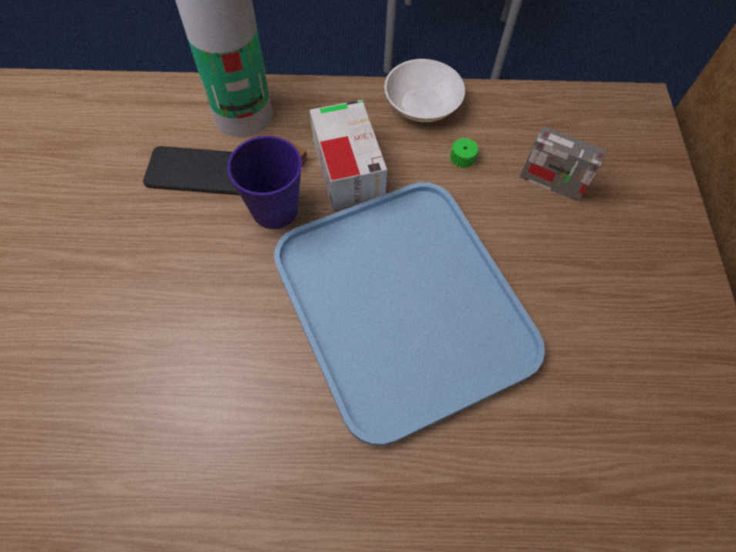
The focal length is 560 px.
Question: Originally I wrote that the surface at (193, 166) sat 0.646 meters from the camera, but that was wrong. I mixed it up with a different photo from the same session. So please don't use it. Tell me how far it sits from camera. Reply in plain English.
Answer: Looks like 0.782 meters.

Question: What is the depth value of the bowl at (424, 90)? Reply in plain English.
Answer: Close to 0.862 meters.

